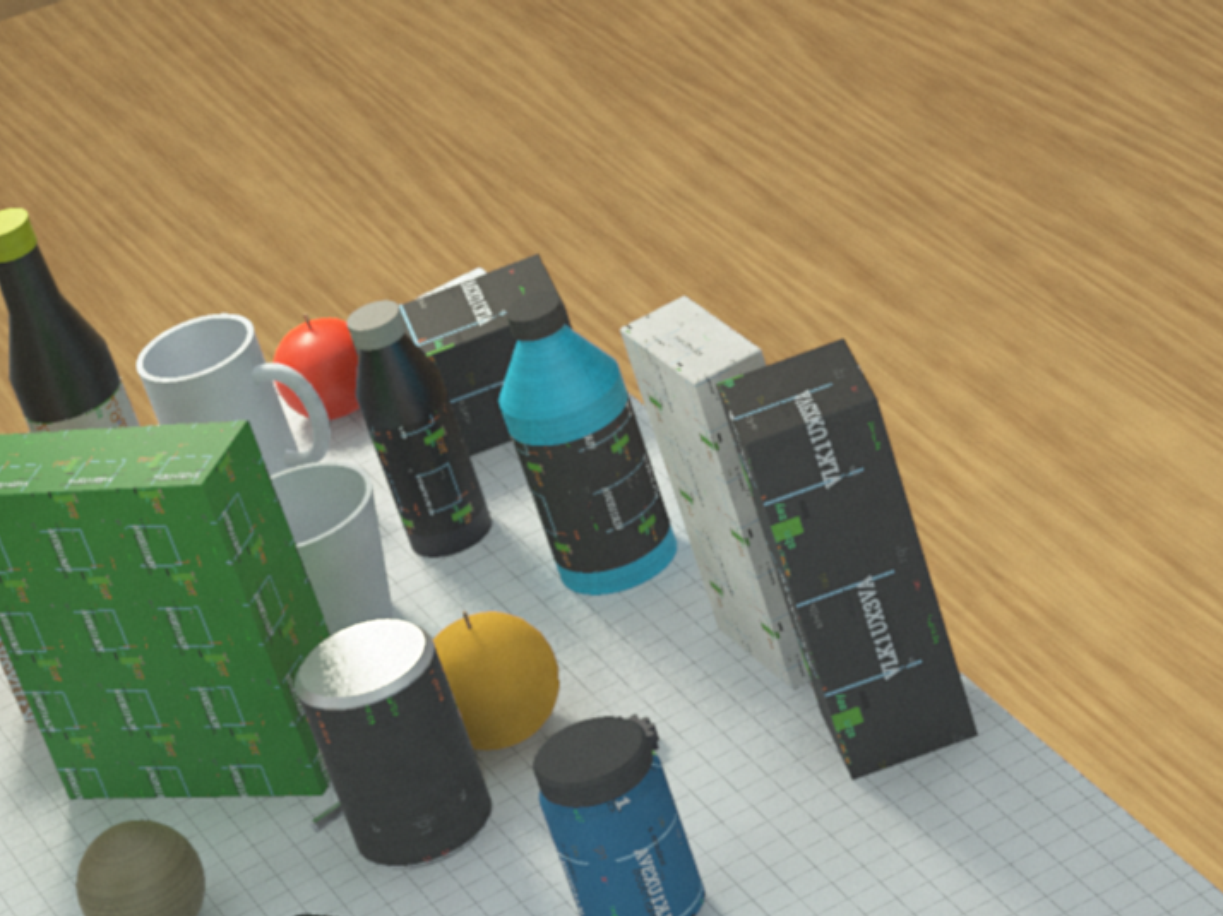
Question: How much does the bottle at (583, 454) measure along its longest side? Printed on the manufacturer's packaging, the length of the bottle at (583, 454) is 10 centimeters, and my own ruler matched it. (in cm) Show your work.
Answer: True size ~ 10.0 cm (as stated)
So the length is 10.0 cm.
